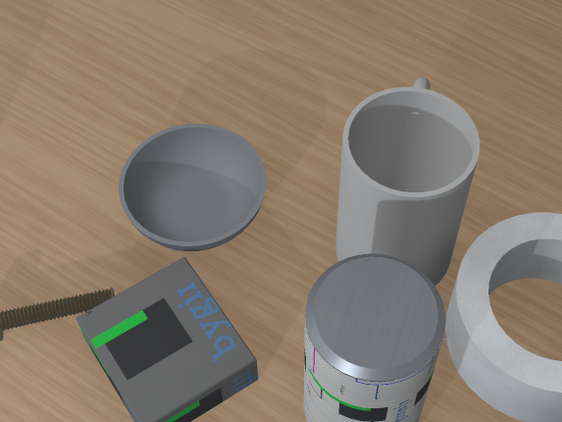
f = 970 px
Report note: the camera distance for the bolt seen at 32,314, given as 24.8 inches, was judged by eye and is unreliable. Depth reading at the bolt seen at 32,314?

roughly 22.7 inches

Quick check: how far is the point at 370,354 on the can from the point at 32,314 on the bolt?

roughly 9 inches

